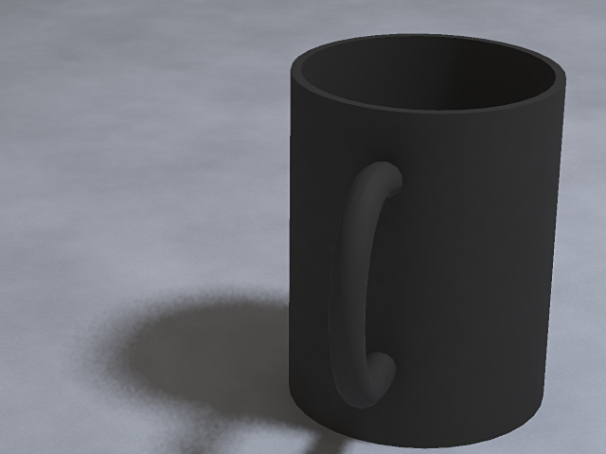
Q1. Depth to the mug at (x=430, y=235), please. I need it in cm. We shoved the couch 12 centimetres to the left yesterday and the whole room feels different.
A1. 45.8

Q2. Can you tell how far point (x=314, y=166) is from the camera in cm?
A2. 46.9

